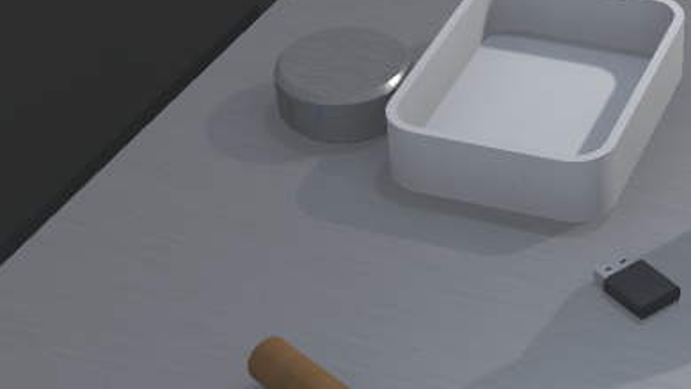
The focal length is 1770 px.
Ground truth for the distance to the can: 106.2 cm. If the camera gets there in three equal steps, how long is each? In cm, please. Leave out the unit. 35.4
